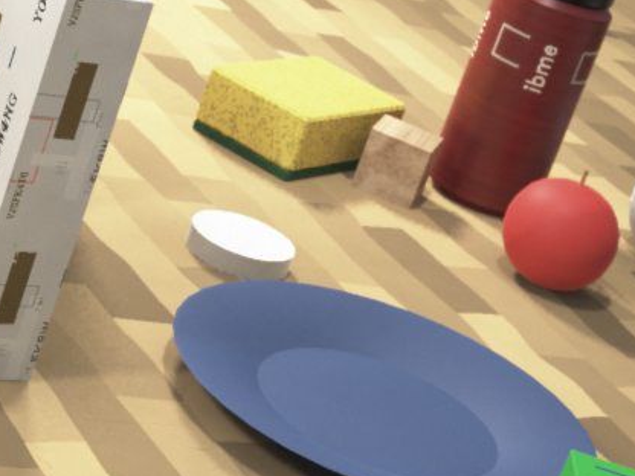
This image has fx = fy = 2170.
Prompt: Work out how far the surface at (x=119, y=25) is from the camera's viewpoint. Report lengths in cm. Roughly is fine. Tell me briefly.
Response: It's 83 centimeters away.

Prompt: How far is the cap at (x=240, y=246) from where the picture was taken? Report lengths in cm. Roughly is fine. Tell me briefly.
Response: 107 centimeters or so.

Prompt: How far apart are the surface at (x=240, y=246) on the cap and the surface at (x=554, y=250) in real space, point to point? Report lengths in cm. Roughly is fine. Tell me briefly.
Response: I get 19 centimeters.

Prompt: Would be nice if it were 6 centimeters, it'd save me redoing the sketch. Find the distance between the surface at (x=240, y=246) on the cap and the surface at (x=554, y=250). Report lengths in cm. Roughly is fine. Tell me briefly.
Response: Just about 19 centimeters.

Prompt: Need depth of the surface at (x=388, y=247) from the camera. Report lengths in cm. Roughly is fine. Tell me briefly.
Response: 118 centimeters.

